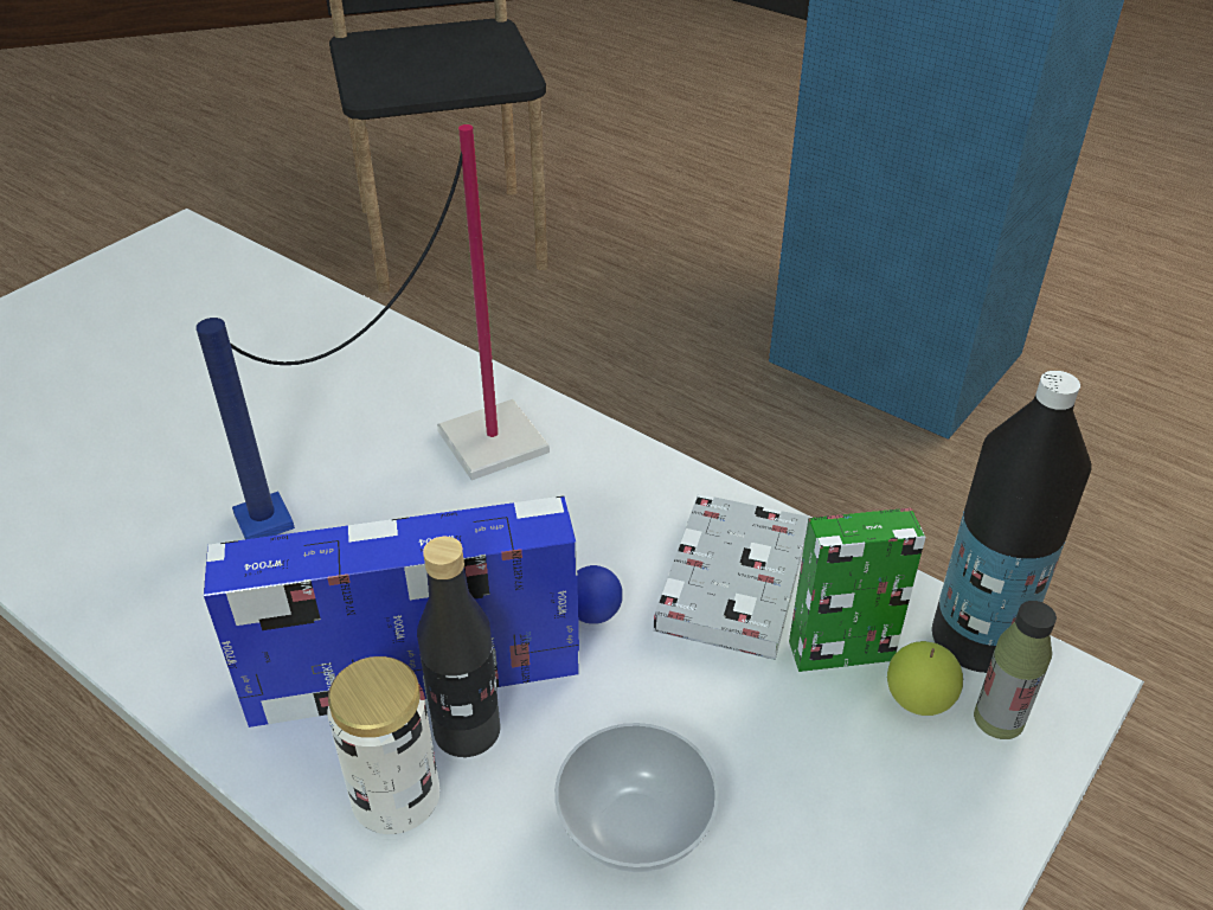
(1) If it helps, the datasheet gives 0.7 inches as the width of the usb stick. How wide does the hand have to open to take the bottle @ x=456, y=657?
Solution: 2.2 inches.
